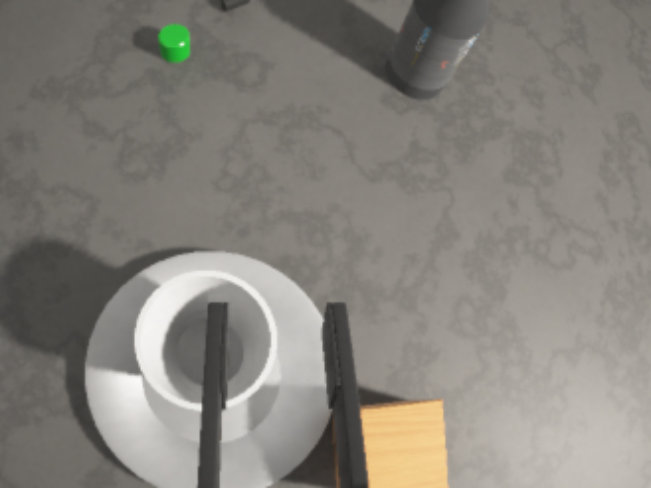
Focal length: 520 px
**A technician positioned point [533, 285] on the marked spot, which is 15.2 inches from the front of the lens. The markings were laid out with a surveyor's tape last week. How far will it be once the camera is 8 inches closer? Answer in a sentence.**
It works out to 7.2 inches.

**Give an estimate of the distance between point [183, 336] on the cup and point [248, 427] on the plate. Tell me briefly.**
2.8 inches

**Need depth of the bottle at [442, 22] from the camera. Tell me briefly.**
12.9 inches from the camera.

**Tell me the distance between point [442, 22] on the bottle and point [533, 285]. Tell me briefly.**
8.1 inches

